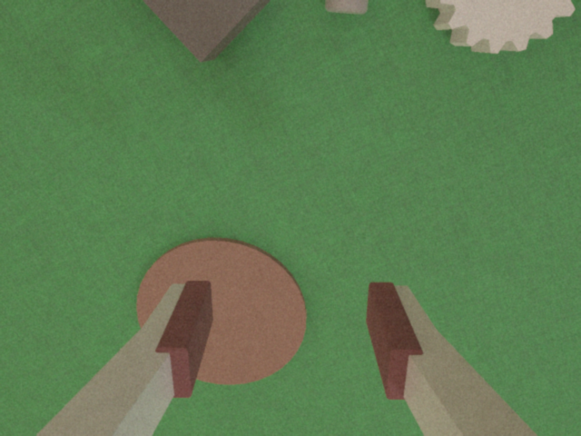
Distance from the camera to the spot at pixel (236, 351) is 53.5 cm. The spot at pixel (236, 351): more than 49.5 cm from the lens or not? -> Yes
